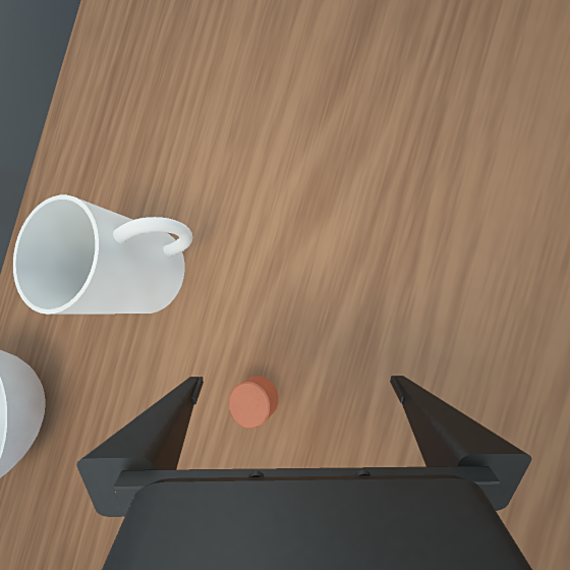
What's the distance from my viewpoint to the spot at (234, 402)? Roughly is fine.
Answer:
21 centimetres
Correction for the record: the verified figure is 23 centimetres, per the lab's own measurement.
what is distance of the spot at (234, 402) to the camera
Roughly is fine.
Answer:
23 centimetres
